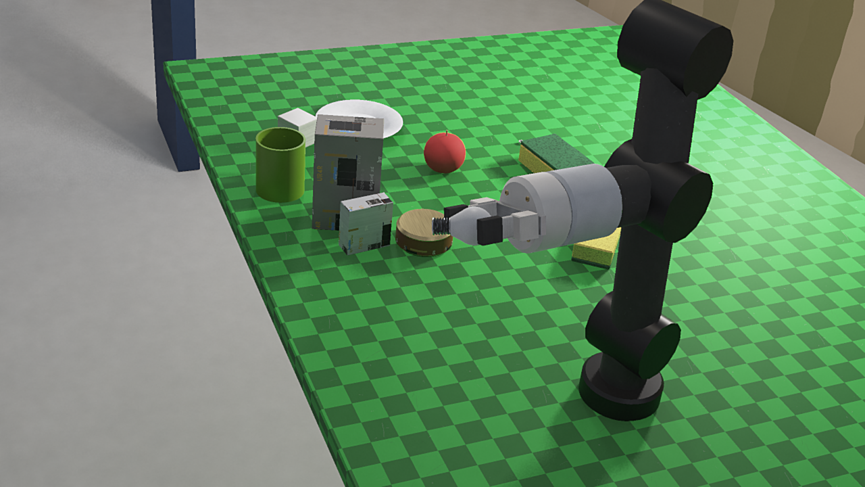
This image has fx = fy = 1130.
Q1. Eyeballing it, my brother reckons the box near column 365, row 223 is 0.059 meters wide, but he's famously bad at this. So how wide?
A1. It measures about 0.076 meters.

